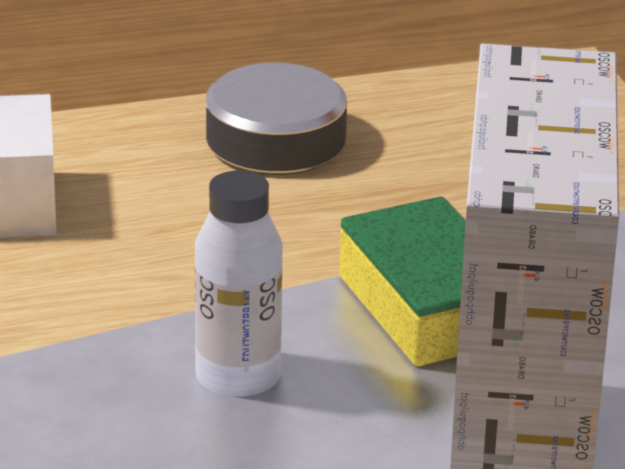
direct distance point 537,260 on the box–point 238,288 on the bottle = 0.214 metres
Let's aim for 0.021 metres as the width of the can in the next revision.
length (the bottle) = 0.119 metres
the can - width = 0.084 metres
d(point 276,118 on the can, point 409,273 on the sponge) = 0.188 metres
